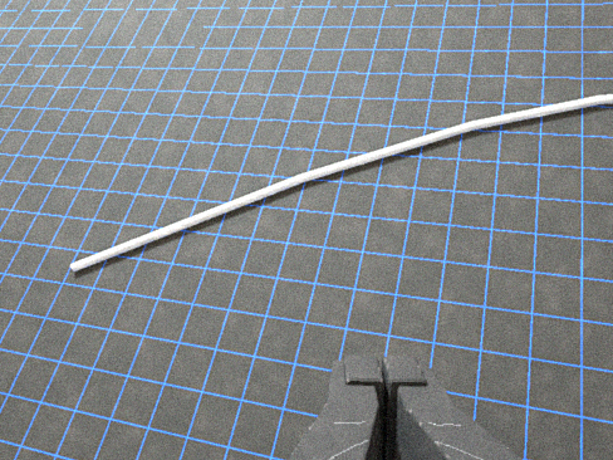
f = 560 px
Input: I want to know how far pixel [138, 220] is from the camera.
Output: 22.8 cm
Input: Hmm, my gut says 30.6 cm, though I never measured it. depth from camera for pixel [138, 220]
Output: 22.8 cm
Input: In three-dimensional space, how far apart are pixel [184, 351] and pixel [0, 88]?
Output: 19.1 cm
